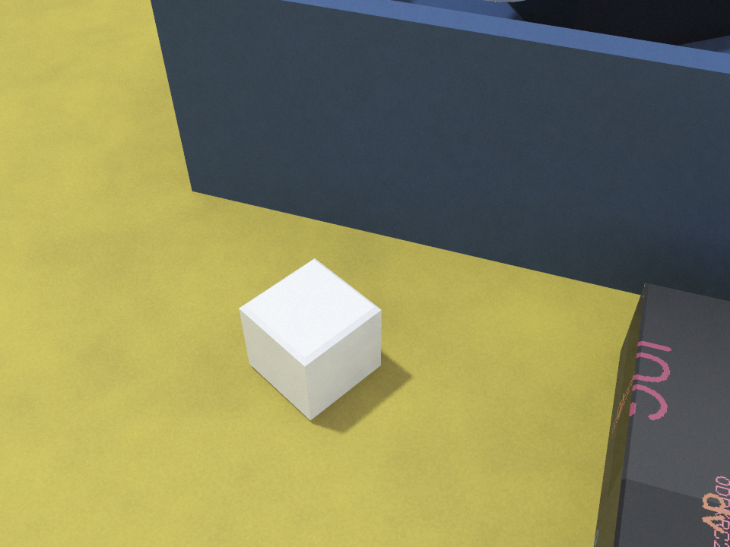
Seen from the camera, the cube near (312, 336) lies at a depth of 191 mm.
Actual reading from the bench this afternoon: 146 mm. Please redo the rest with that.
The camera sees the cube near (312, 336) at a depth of 146 mm.
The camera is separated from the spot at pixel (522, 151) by 162 mm.
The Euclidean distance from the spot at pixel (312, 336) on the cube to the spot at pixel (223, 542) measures 39 mm.
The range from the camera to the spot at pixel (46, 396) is 161 mm.
